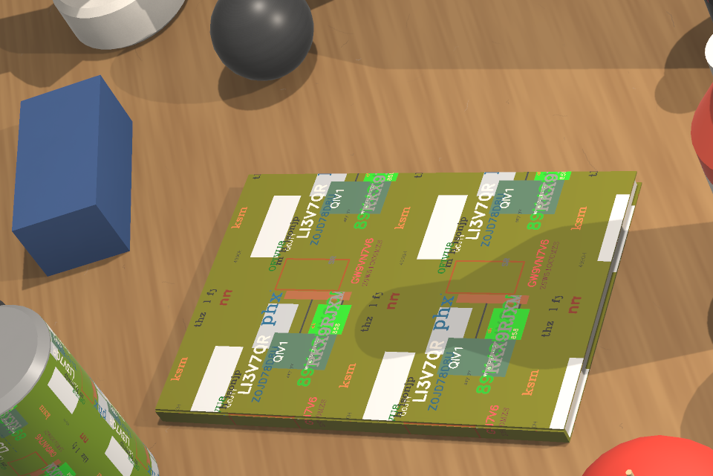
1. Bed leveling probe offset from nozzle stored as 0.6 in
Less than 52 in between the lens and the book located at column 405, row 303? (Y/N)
Y
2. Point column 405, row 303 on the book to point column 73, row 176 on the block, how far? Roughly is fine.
~8 in
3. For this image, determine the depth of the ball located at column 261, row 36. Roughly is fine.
~47 in
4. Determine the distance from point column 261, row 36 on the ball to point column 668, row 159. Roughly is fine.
~9 in
